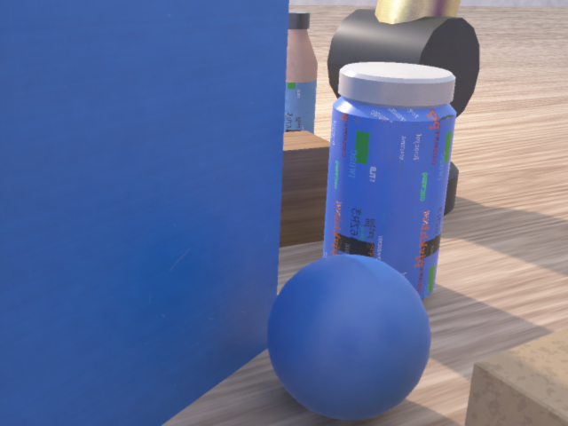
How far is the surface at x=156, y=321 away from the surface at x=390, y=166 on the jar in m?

0.147

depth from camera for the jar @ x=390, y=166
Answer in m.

0.349

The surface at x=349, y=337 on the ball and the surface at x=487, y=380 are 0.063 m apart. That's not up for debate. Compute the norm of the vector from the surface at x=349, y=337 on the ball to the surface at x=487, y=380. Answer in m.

0.063

